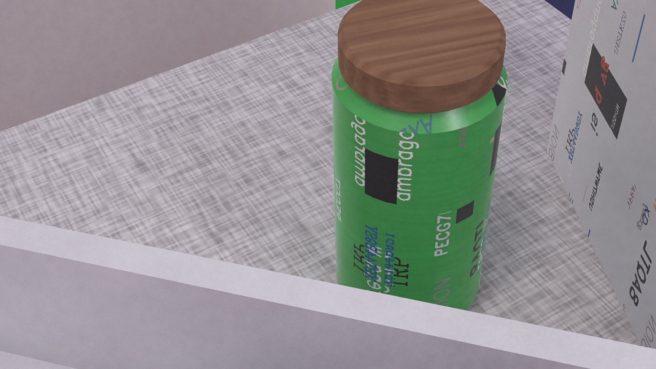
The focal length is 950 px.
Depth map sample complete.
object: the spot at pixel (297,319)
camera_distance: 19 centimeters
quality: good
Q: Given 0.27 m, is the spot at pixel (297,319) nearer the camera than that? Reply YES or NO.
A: YES
